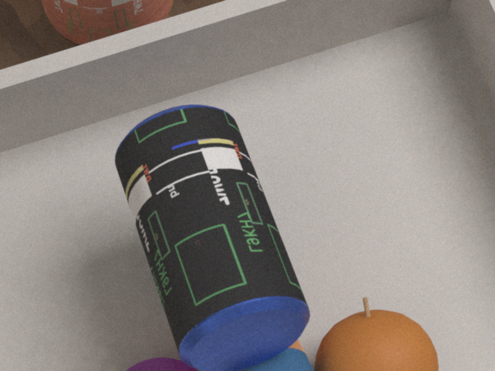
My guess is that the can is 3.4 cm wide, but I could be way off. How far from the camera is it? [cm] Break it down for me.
Real span ≈ 6.5 cm
Edge pixels: (146, 258), (272, 216)
Apparent span = √((272 - 146)² + (258 - 216)²) = 133 px
Focal length ≈ 1520 px
Depth = focal length × real span / apparent span = 1520 × 6.5 / 133 = 74.3 cm
